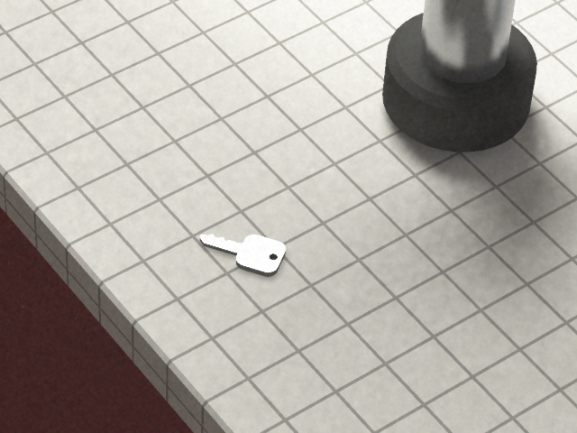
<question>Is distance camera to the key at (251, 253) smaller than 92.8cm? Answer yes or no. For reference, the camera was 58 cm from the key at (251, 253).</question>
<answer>Yes.</answer>
